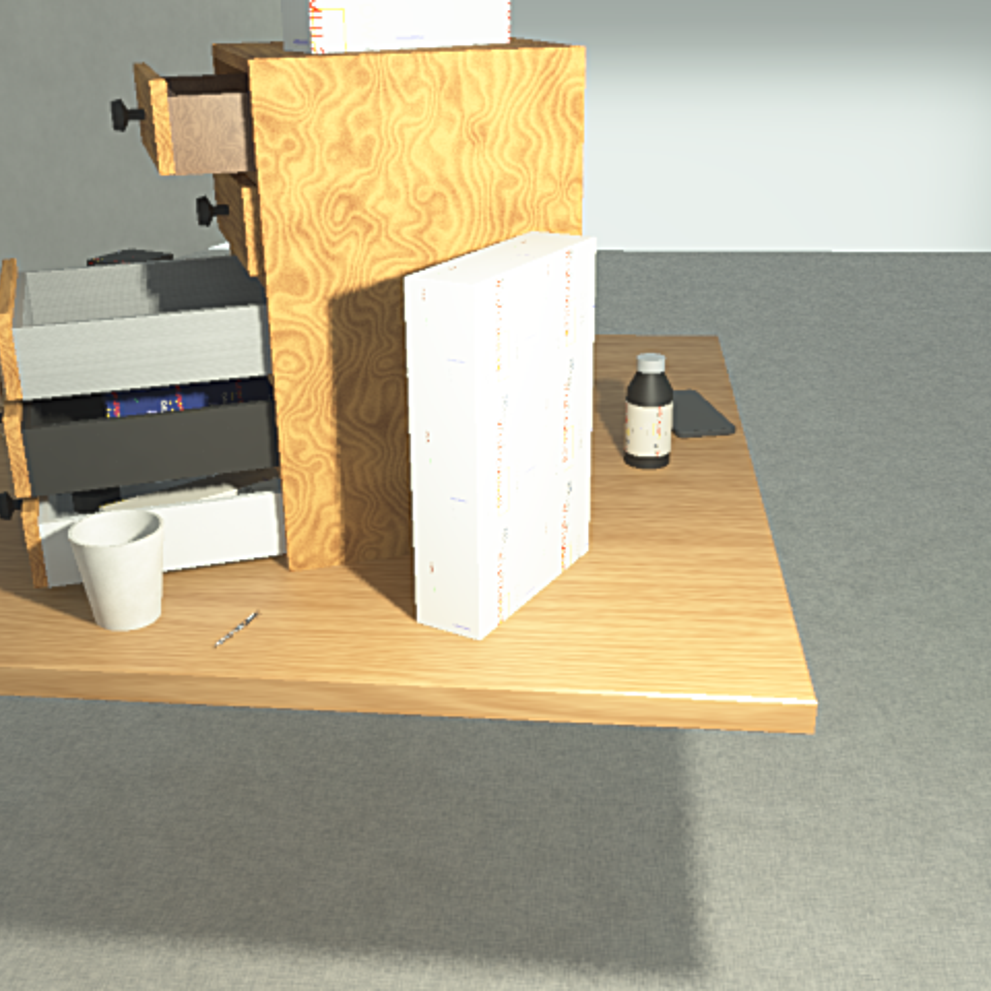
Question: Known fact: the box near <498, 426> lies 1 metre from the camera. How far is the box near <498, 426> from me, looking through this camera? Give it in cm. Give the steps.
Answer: Depth = 100.0 cm, as given
There's nothing to calculate: the depth is 100.0 cm.
